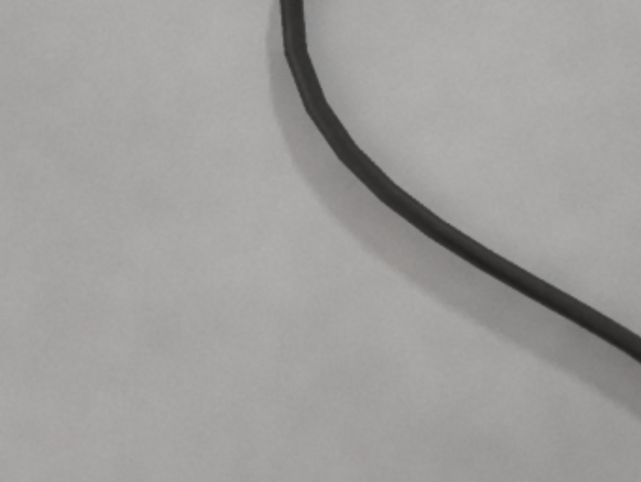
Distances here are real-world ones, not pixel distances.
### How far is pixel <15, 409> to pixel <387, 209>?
105 mm

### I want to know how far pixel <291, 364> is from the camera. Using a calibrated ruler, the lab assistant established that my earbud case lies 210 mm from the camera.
186 mm

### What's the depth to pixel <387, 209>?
179 mm

